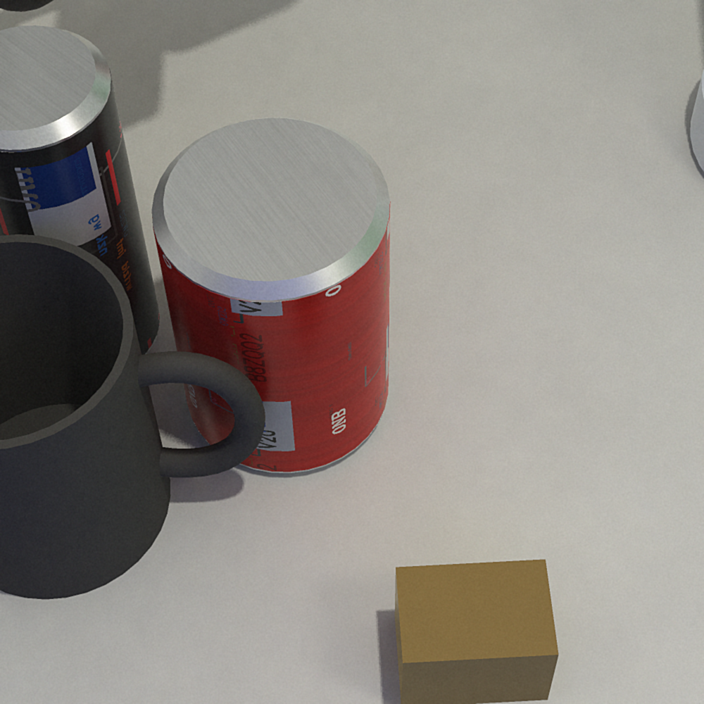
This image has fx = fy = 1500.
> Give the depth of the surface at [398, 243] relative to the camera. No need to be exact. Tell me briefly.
Estimated at 59 centimetres.
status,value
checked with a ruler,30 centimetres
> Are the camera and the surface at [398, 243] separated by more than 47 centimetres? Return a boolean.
false
